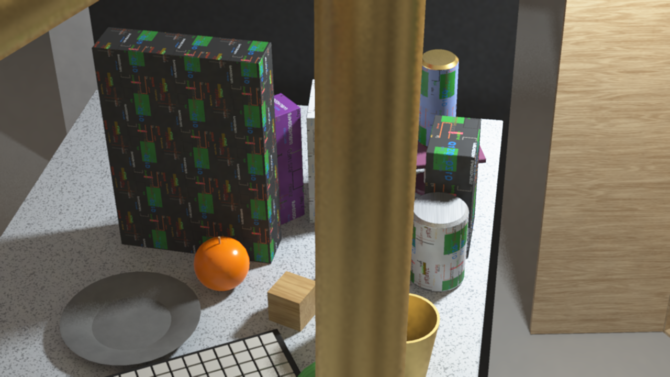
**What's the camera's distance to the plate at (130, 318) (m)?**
1.47 metres

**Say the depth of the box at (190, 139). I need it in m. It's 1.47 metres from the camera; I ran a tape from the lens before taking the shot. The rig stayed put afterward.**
1.47 metres

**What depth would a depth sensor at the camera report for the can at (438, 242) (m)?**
1.46 metres

